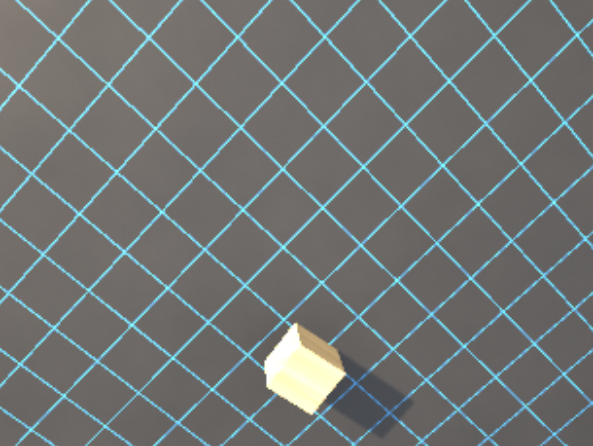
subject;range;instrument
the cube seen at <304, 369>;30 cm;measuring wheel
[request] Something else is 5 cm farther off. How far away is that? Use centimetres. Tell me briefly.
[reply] It works out to 35 cm.
